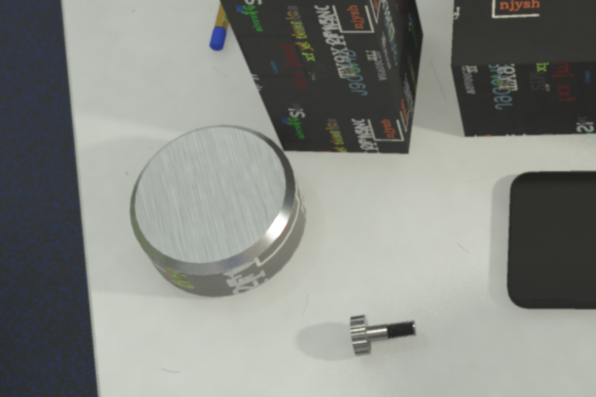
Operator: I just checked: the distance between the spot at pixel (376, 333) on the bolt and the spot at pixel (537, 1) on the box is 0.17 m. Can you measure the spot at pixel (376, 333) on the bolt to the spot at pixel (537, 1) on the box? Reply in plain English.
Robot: I get 0.17 m.
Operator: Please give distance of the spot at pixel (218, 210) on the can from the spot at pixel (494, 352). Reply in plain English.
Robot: It comes to 0.144 m.
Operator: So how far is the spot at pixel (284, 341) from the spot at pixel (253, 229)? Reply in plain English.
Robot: 0.055 m
